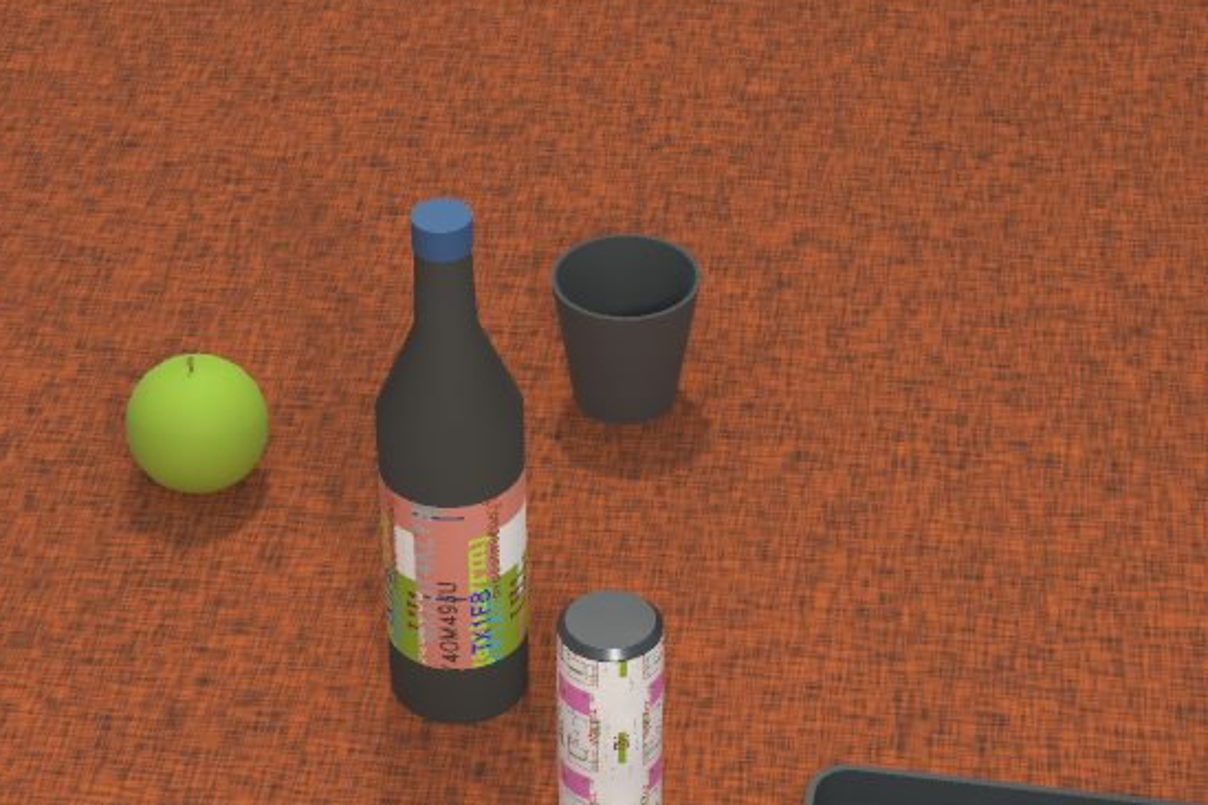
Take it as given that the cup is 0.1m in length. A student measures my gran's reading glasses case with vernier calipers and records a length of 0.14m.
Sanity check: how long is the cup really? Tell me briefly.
You said it's 0.1m.
